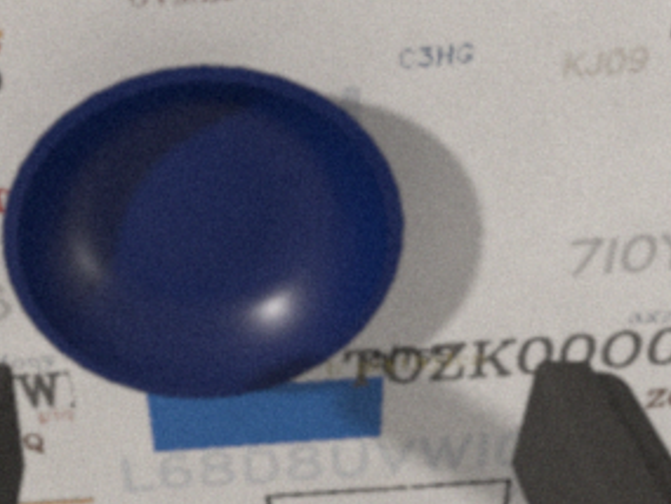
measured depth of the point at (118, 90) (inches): 6.2
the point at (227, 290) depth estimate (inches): 8.1
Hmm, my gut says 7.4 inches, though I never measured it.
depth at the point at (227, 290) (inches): 8.1
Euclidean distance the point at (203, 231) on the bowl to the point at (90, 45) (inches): 1.8
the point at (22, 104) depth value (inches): 7
